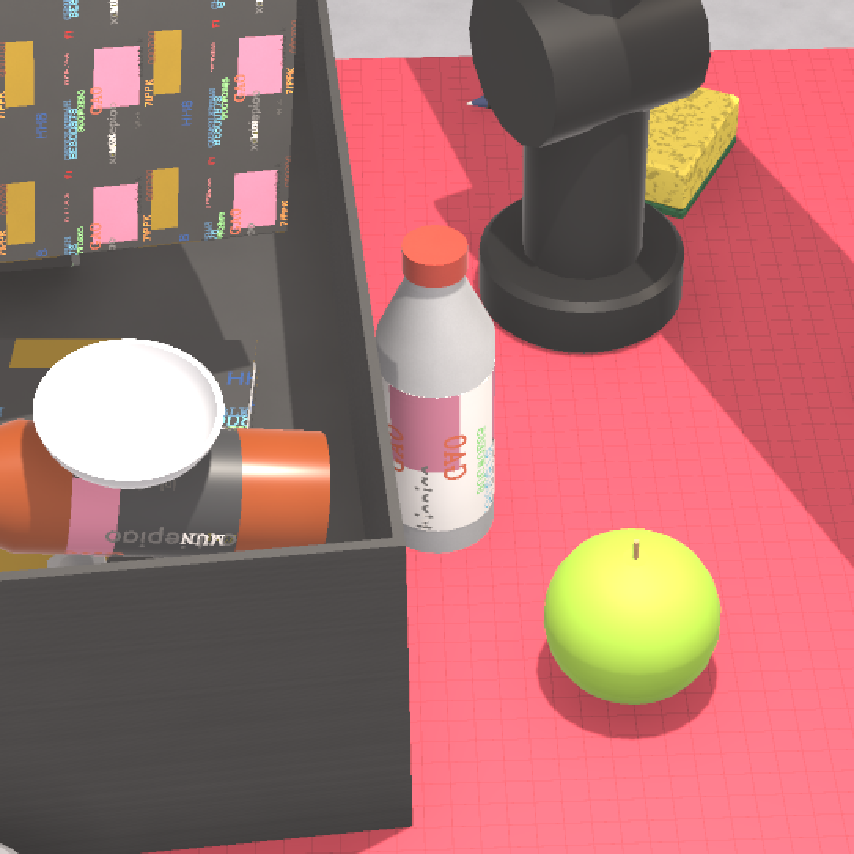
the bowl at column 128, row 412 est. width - 8.2 centimetres
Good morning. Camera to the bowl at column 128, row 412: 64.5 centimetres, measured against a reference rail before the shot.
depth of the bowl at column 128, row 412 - 64.5 centimetres
